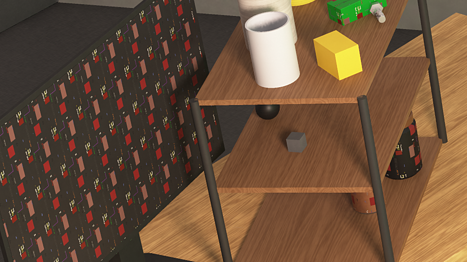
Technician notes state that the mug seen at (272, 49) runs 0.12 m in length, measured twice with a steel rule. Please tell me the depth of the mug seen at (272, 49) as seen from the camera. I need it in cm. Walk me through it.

Actual size ≈ 12.0 cm (given)
Opposite edges: (265, 12), (279, 86)
Size in pixels = sqrt((279 - 265)^2 + (86 - 12)^2) = 75 px
Focal length ≈ 2150 px
Distance = focal length * actual size / size in pixels = 2150 * 12.0 / 75 = 344.0 cm
